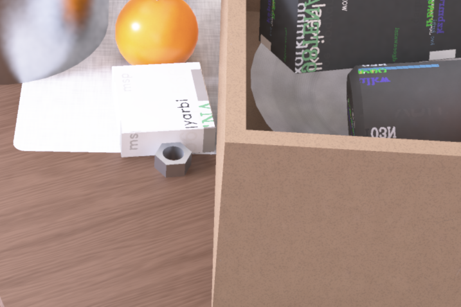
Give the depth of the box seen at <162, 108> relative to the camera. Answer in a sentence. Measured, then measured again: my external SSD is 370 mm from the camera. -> That's 965 mm.
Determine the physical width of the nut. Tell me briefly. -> Maybe 29 mm.
